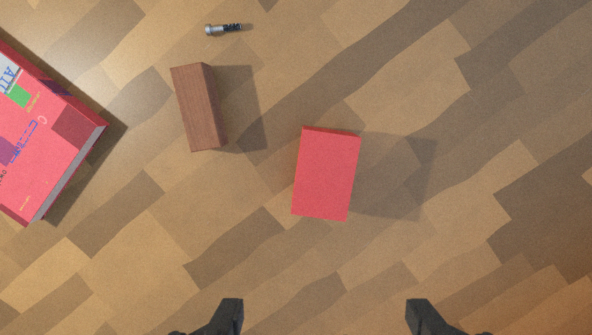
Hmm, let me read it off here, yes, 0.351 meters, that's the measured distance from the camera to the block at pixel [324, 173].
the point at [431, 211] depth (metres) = 0.425
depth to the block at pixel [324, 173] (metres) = 0.351
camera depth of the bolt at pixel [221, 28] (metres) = 0.369
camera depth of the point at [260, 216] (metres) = 0.43
